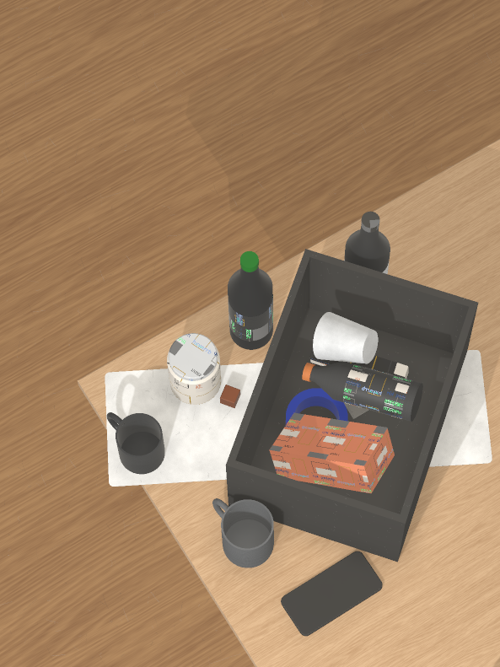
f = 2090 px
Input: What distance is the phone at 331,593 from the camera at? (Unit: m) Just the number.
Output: 3.48
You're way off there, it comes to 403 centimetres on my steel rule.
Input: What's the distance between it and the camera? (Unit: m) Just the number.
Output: 4.03
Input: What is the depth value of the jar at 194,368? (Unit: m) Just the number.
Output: 4.06
